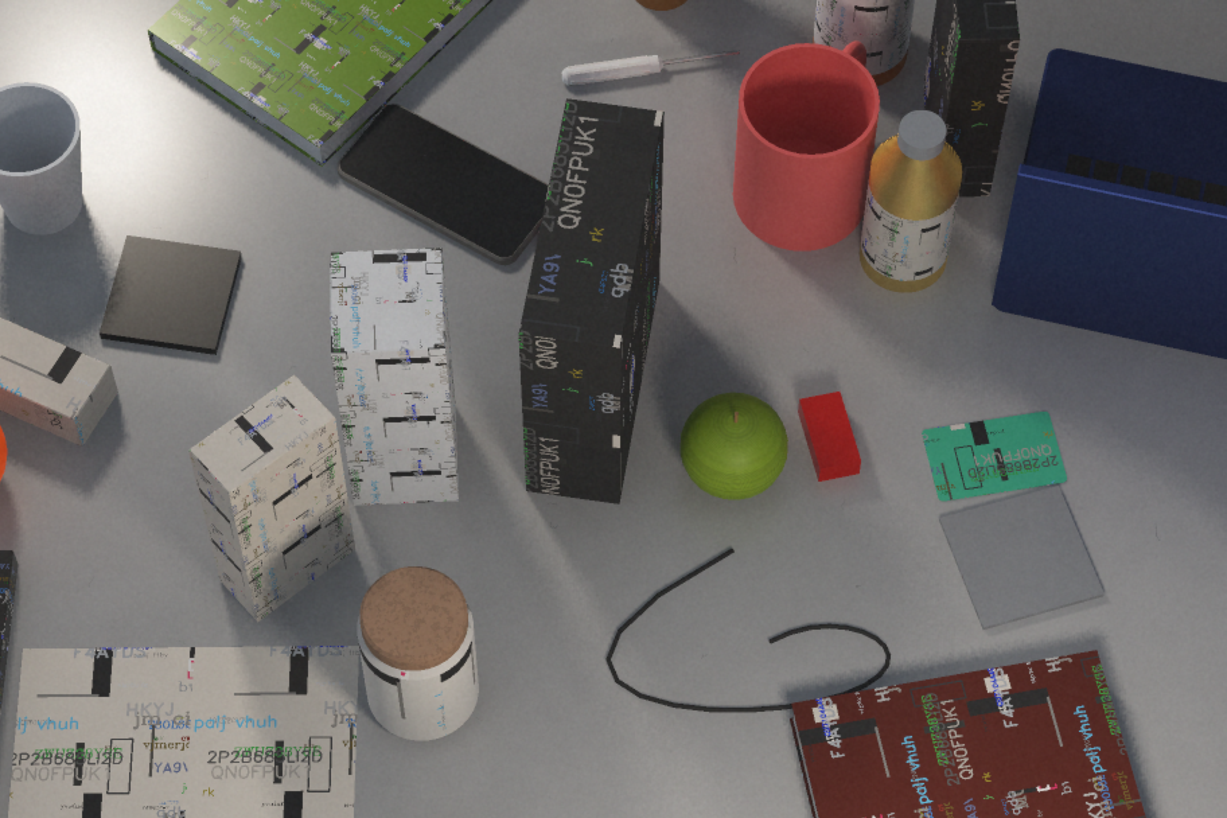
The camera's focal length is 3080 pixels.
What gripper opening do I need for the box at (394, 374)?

0.07 meters, roughly.

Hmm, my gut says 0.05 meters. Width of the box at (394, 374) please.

Close to 0.07 meters.

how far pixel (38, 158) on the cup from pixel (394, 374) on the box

Around 0.39 meters, point to point.

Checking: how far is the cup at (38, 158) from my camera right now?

Depth: 2.08 meters.

